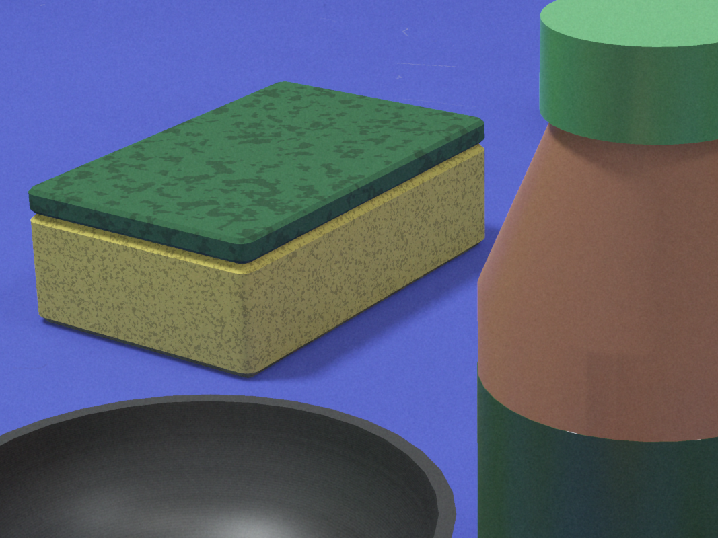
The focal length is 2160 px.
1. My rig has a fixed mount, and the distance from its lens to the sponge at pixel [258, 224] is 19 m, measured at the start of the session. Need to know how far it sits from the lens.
That 19 m doesn't fit this picture. I'd estimate 18.9 inches.
